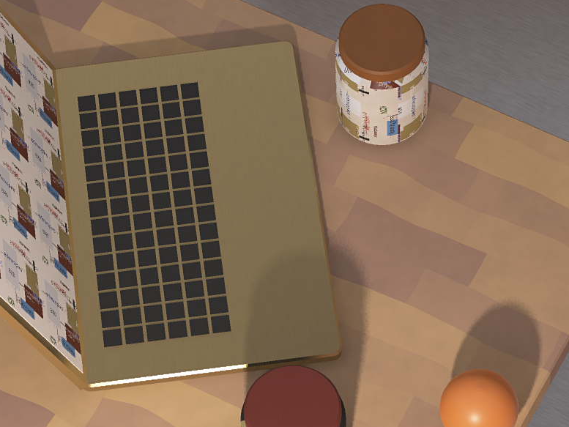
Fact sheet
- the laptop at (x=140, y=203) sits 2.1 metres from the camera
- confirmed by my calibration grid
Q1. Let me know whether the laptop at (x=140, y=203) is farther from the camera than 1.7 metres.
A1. yes

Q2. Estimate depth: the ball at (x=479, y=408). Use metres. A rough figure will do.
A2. approx. 2 metres

